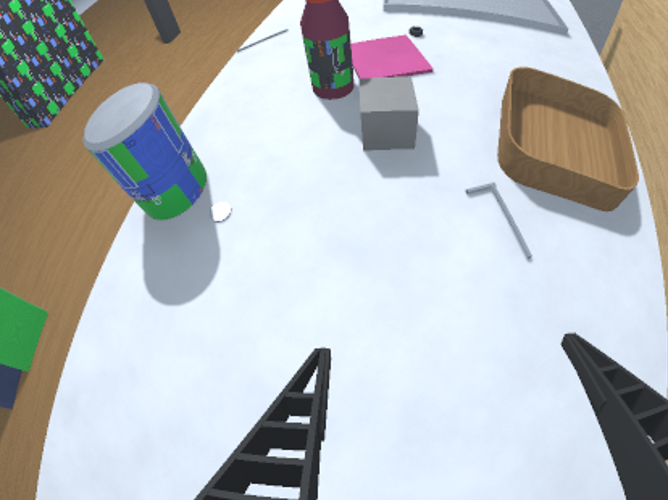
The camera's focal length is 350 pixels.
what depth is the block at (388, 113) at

271 mm.

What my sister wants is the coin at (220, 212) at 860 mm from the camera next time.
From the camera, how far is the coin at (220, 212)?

299 mm.

